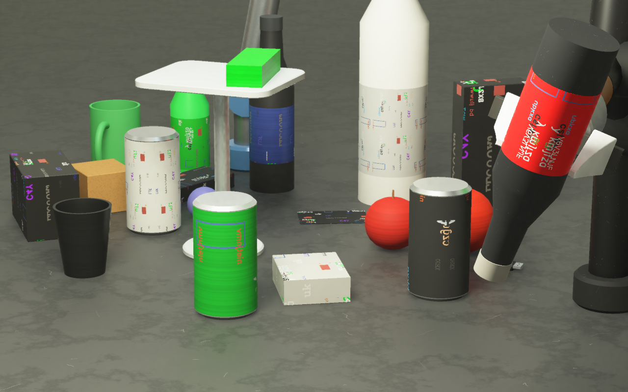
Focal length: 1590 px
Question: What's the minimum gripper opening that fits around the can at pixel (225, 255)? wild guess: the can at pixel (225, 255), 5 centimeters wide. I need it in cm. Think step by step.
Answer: Distance from the camera ~ 163.6 cm
Edge pixels: (193, 255), (256, 255)
Size in the image = 256 - 193 = 63 px
Real size = distance from the camera * size in the image / focal length = 163.6 * 63 / 1590 = 6.5 cm
